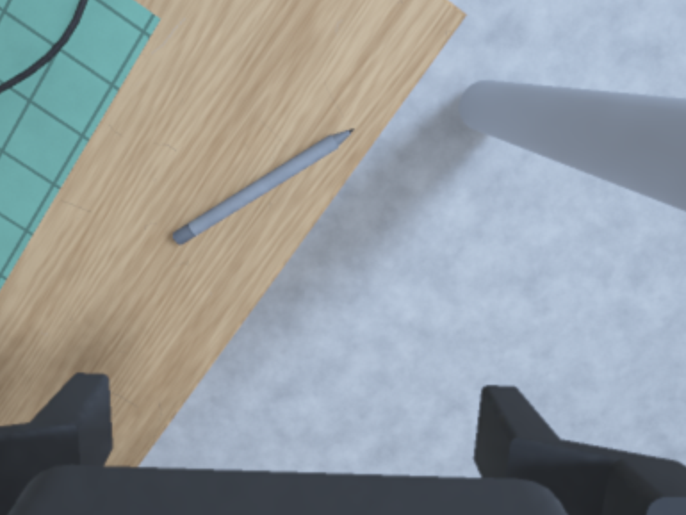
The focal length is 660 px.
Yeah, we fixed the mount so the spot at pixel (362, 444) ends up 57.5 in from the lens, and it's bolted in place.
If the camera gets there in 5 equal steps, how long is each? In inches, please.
11.5

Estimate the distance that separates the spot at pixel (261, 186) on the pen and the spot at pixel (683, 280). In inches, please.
49.9

